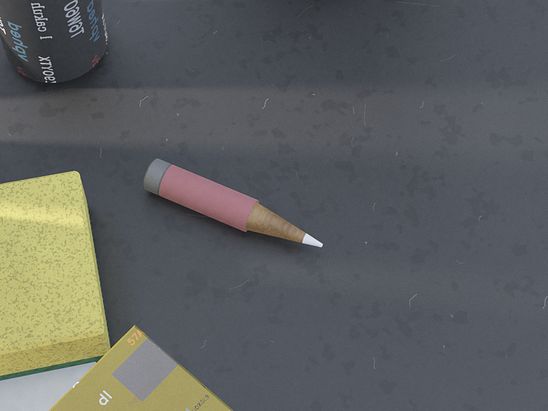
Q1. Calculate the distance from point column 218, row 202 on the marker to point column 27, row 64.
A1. around 13.9 cm

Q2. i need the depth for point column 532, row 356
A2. around 55.9 cm

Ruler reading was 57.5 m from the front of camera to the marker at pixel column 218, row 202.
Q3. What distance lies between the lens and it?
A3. Roughly 57.5 cm. The 57.5 m figure must have the wrong number or unit.

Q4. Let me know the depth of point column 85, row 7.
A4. around 58.3 cm

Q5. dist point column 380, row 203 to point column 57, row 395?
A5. around 20.2 cm

